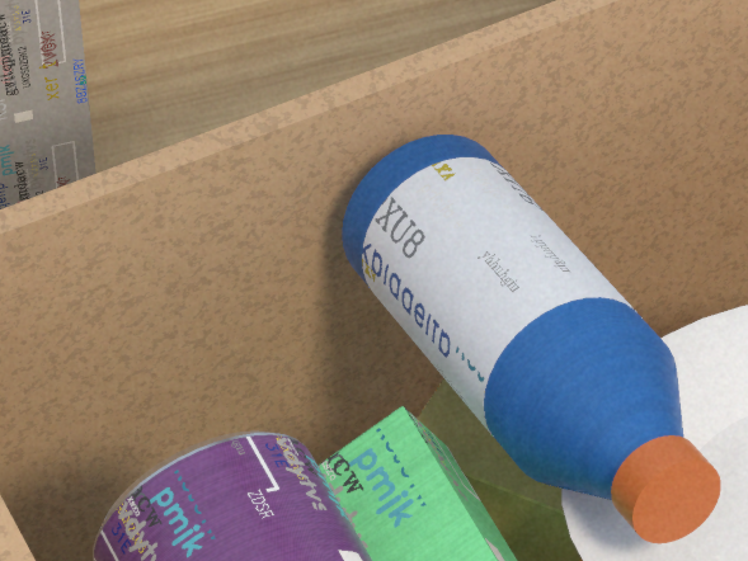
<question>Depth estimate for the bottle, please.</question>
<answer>The depth is 112 cm.</answer>
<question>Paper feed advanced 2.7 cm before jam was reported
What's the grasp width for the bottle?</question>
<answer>Around 5.8 cm across.</answer>
